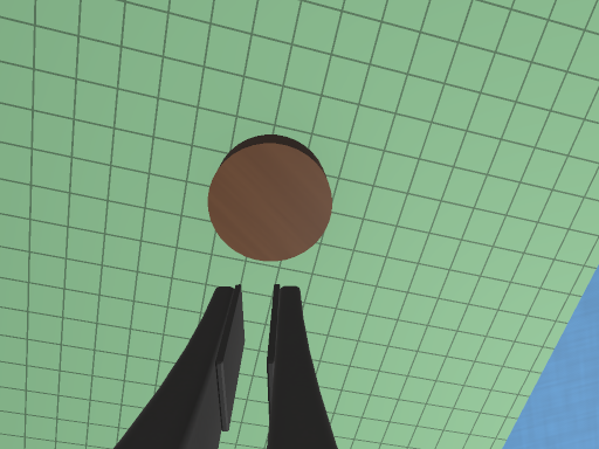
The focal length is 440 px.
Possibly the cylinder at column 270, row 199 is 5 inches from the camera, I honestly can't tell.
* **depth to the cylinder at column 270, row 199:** 7 inches
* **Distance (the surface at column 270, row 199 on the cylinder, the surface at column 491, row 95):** 4 inches
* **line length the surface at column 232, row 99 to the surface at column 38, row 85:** 3 inches
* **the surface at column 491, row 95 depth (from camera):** 7 inches
